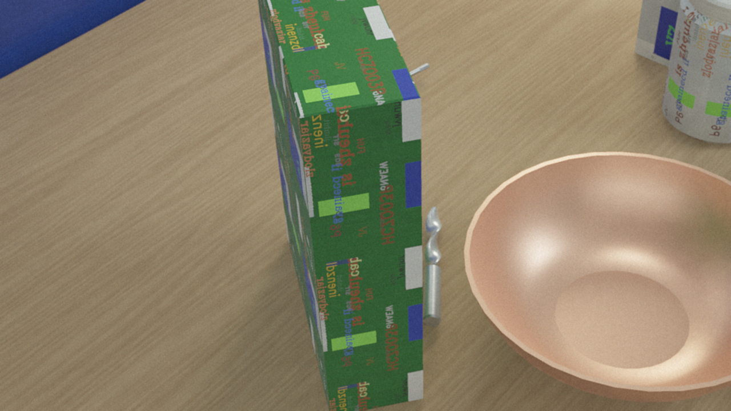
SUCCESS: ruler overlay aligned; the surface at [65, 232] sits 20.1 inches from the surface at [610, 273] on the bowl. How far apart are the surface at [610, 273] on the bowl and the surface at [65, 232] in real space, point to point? 20.1 inches
